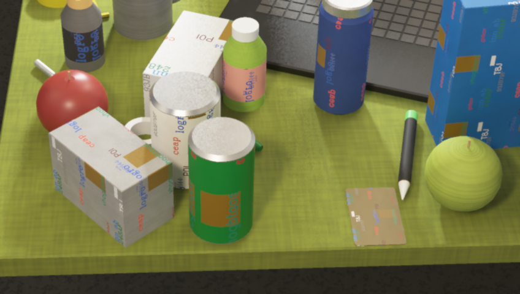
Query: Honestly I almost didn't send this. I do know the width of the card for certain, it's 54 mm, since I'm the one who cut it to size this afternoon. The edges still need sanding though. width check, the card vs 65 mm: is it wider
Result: no
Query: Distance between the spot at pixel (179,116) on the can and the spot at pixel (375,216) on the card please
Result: ~235 mm
